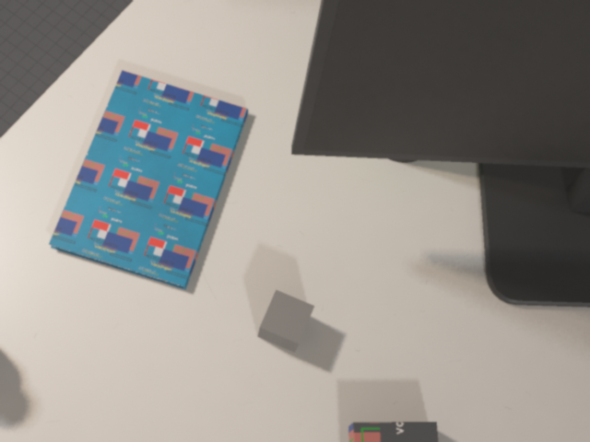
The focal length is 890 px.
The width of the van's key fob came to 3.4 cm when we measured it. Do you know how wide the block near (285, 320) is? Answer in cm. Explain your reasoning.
Distance ≈ 74.6 cm
Edges: (265, 312), (304, 329)
Size in the image = sqrt((304 - 265)^2 + (329 - 312)^2) = 43 px
Actual size = distance * size in the image / focal length = 74.6 * 43 / 890 = 3.6 cm
